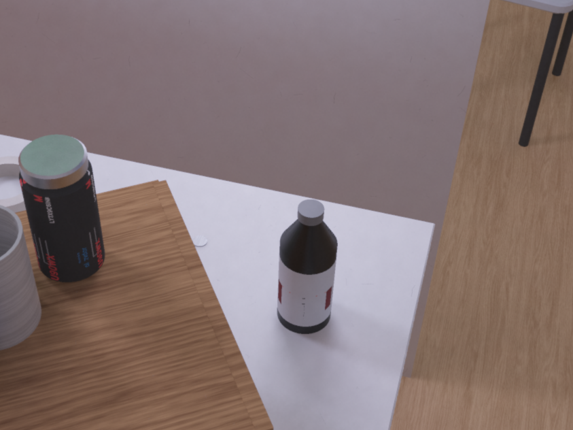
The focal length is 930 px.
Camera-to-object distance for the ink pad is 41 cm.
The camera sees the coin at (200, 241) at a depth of 125 cm.
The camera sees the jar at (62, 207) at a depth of 76 cm.
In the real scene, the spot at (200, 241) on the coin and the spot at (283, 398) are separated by 27 cm, point to point.
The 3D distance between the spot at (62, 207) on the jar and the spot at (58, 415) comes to 17 cm.
